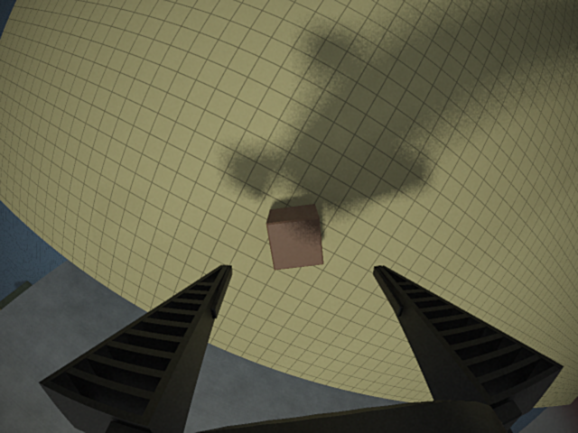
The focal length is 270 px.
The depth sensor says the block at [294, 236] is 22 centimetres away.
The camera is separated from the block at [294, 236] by 22 centimetres.
